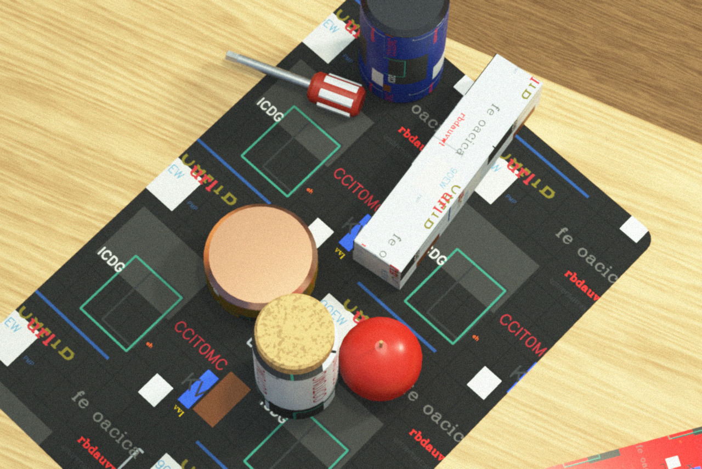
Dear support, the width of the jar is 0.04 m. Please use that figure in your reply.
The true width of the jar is 0.04 m.
